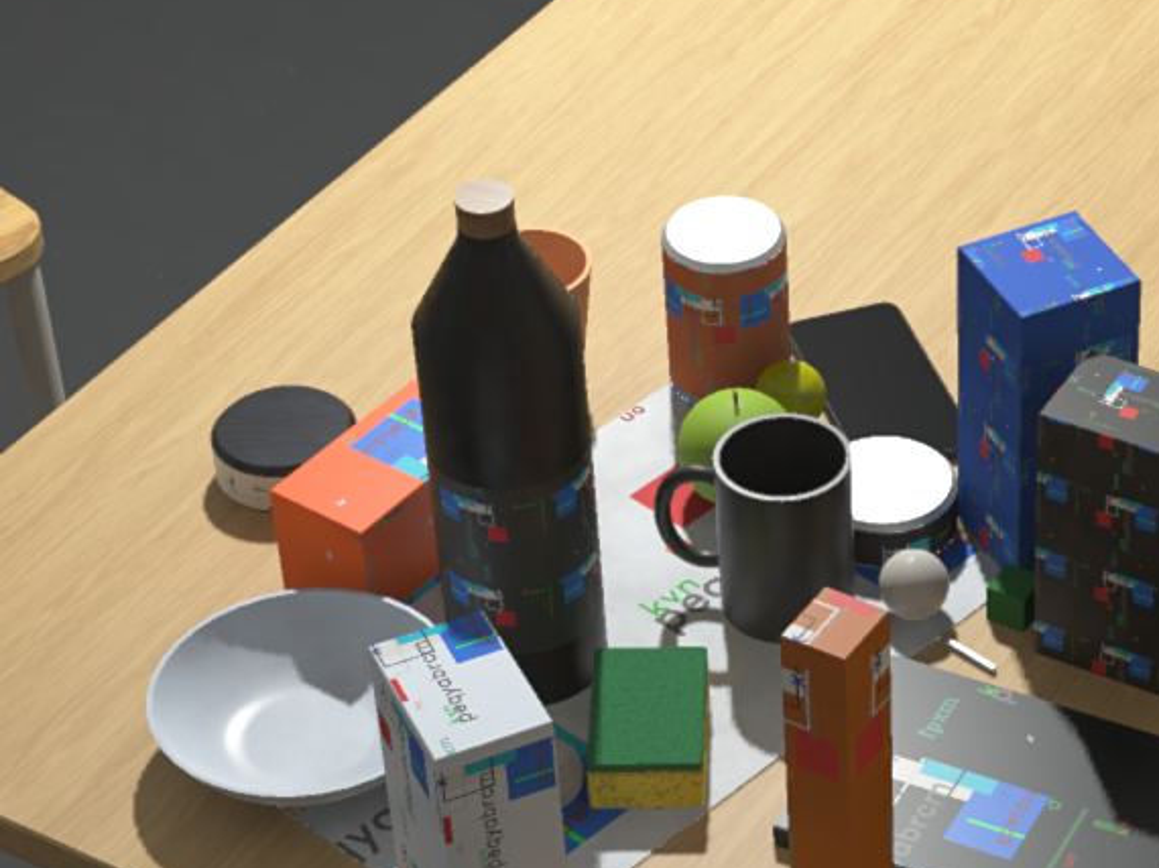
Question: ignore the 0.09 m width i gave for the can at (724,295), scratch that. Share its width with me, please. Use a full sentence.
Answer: Measured across, the can at (724,295) comes to 0.07 m.

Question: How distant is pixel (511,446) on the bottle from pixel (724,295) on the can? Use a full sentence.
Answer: Taking depth into account, pixel (724,295) on the can and pixel (511,446) on the bottle are 0.29 m apart.

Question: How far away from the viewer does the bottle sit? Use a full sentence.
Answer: The bottle has a depth from the camera of 2.01 m.

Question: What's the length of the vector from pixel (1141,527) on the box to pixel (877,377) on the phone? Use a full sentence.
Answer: In the real scene, pixel (1141,527) on the box and pixel (877,377) on the phone are separated by 0.33 m, point to point.

